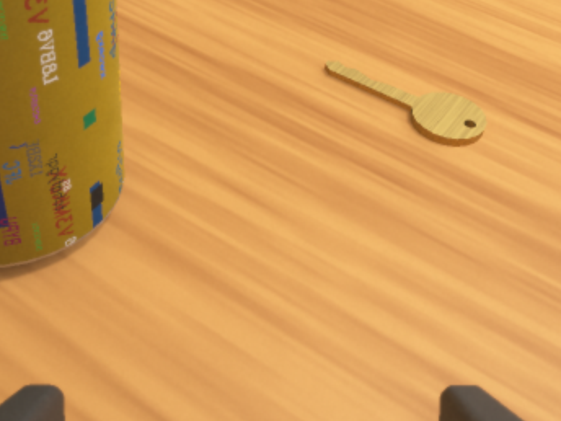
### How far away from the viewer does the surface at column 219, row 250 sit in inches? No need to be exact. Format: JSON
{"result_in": 8}

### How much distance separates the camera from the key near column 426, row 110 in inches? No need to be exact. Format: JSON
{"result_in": 10}

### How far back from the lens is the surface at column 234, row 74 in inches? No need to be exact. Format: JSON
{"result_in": 10}

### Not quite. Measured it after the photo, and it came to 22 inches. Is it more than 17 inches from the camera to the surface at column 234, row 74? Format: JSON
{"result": true}

